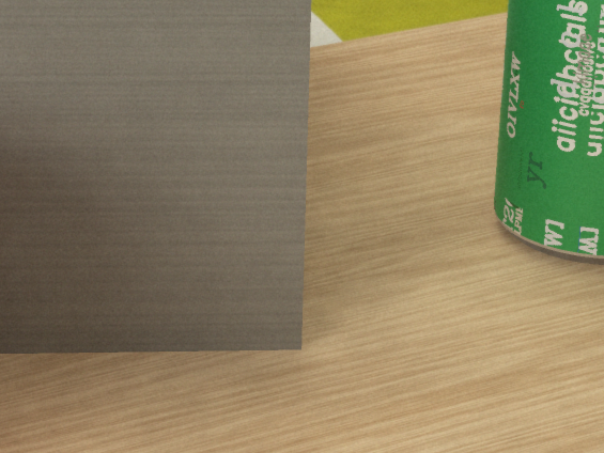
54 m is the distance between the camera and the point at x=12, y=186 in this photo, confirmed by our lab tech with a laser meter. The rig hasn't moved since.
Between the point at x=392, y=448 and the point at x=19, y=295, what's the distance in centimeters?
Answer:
About 11 centimeters, straight-line.
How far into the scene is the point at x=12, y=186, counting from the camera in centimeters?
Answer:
I think there's been a mix-up: it looks like 54 centimeters, not 54 m.
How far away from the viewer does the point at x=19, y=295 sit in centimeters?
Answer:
55 centimeters from the camera.
